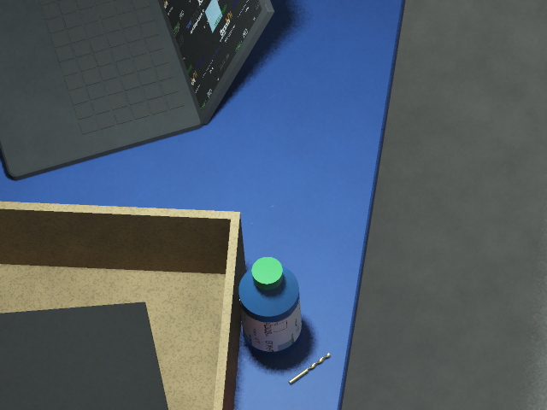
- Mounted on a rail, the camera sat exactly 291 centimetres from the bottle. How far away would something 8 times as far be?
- 2328 centimetres
